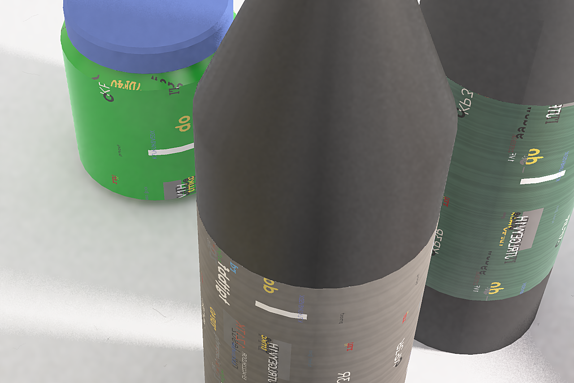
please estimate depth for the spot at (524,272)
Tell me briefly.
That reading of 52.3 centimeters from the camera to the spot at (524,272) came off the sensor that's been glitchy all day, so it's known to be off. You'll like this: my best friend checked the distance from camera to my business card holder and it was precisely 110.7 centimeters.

Close to 42.6 centimeters.

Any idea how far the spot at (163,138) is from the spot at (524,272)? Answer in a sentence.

They're about 17.5 centimeters apart.

